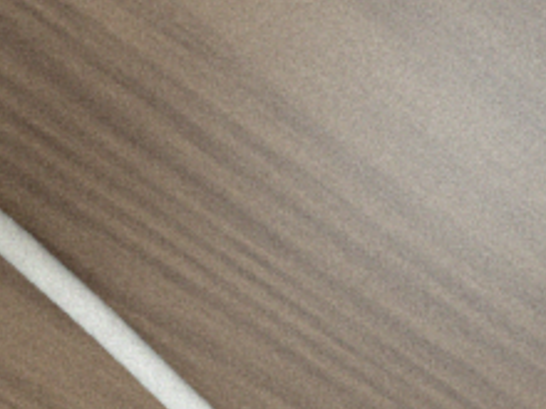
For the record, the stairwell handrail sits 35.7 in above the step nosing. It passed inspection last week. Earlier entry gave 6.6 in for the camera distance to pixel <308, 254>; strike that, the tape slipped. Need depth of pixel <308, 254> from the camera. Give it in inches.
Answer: approx. 6.4 in
